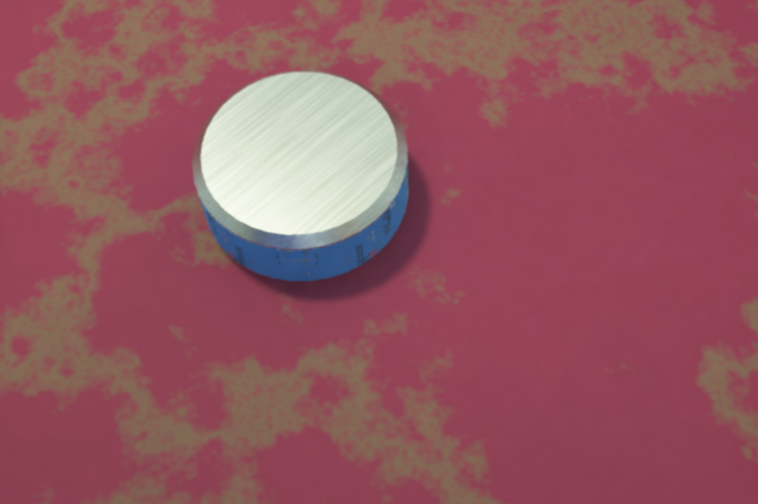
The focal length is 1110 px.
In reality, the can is 3in wide.
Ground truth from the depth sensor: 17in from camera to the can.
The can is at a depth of 17in.
